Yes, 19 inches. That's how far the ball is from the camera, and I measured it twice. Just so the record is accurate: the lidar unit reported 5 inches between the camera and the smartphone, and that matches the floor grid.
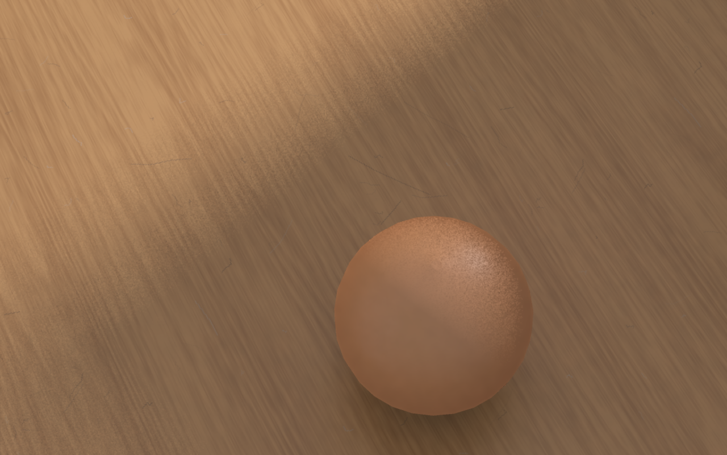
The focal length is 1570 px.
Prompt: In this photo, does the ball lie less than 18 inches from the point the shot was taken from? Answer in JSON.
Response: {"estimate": false}

